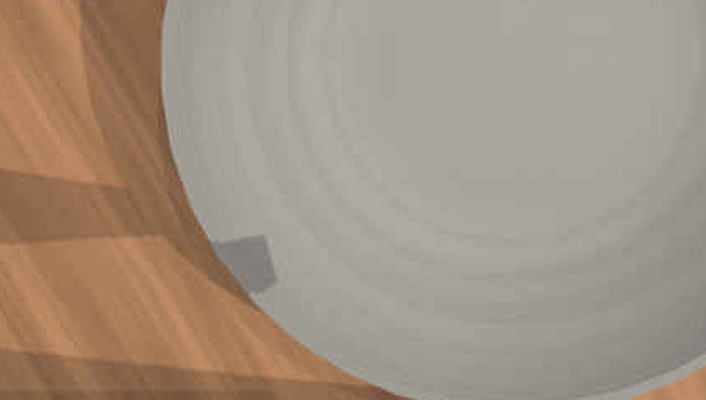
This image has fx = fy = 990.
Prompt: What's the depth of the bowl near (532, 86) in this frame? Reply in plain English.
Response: Around 236 mm.

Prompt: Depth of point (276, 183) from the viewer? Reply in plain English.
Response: Depth: 236 mm.

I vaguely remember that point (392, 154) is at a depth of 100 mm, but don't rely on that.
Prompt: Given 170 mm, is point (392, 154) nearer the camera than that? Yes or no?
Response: no

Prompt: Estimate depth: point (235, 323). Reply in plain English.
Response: About 268 mm from the camera.

